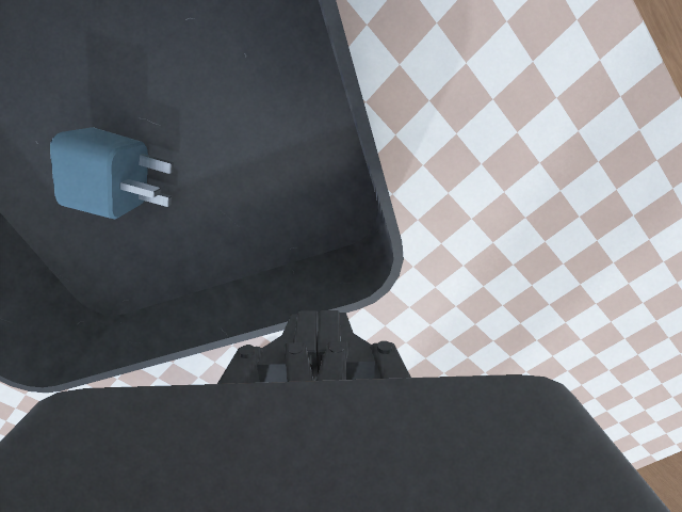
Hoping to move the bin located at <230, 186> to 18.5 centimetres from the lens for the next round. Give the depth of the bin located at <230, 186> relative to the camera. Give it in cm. roughly 21.2 centimetres
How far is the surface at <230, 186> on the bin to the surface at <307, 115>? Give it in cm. roughly 6.8 centimetres
